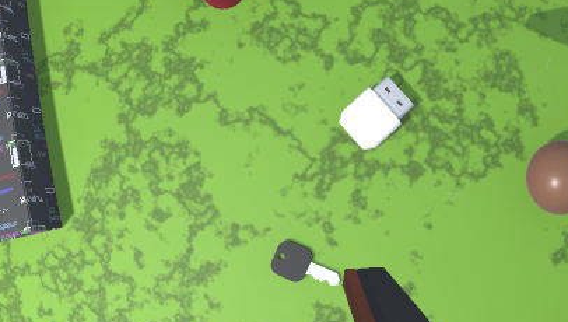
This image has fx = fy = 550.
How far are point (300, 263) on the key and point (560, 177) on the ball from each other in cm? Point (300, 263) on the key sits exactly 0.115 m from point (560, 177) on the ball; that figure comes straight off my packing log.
Using the given value, 11.5 centimeters.
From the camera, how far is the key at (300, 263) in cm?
It's 23.6 centimeters away.
